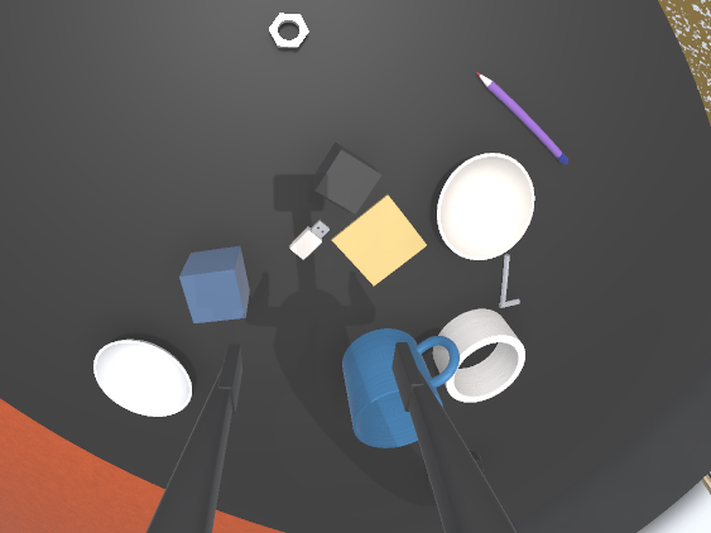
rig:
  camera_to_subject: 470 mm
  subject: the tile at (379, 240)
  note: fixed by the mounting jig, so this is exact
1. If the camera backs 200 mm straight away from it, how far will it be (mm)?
670 mm
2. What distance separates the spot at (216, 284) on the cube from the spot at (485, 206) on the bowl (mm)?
roughly 332 mm
